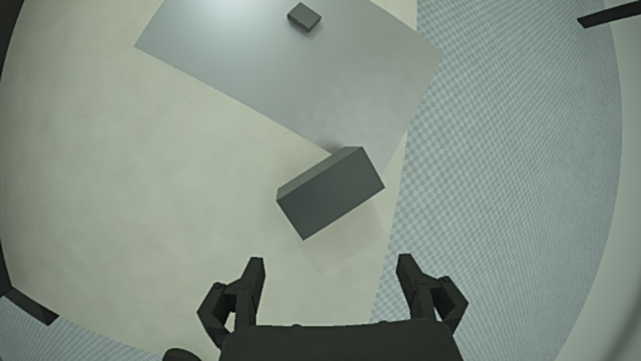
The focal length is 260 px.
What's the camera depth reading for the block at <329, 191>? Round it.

28cm.

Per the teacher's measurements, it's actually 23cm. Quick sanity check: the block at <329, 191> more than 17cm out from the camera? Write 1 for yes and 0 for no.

1

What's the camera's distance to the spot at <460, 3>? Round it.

100cm.

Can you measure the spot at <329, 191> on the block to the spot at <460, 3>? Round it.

143cm.

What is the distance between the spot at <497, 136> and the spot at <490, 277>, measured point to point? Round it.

83cm.

